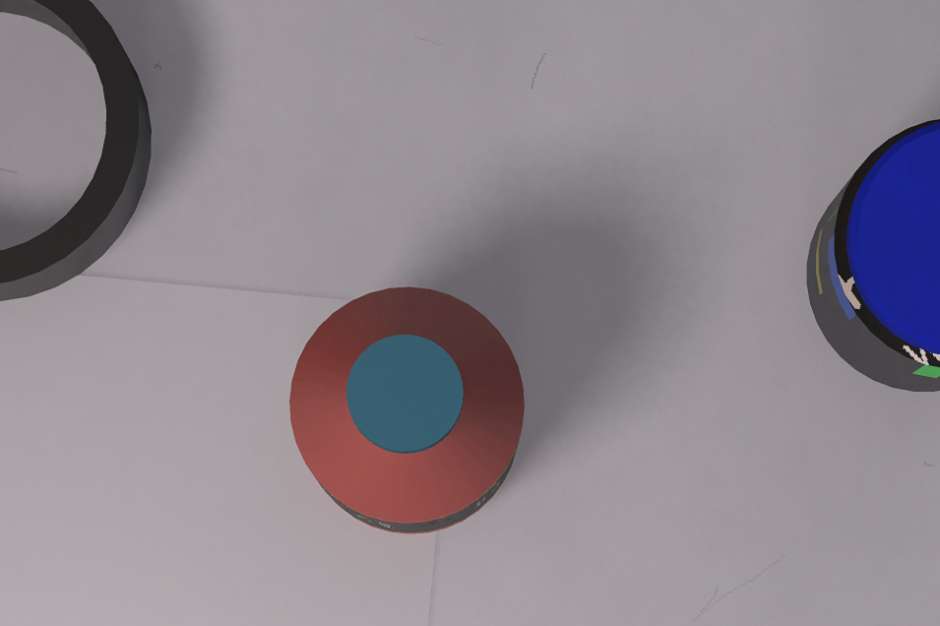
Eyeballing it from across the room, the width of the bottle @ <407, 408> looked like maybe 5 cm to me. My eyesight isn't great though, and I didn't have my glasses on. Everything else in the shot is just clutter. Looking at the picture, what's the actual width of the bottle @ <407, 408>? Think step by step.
Distance ≈ 112.6 cm
Edge pixels: (312, 473), (507, 343)
Size in the image = √((507 − 312)² + (473 − 343)²) = 234 px
Focal length ≈ 4230 px
Actual size = distance × size in the image / focal length = 112.6 × 234 / 4230 = 6.2 cm
